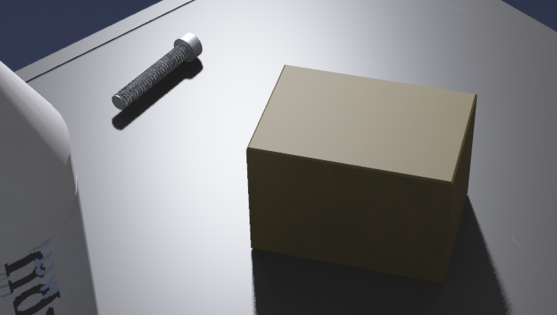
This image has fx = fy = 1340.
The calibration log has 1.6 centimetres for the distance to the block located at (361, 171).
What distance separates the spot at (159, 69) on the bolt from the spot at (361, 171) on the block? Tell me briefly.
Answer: approx 11.4 centimetres
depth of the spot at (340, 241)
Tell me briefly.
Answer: I'd estimate 38.9 centimetres.
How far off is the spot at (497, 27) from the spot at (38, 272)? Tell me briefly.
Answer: Roughly 23.4 centimetres in a straight line.
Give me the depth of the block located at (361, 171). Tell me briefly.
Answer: 1.6 centimetres can't be right. It looks like about 36.9 centimetres.
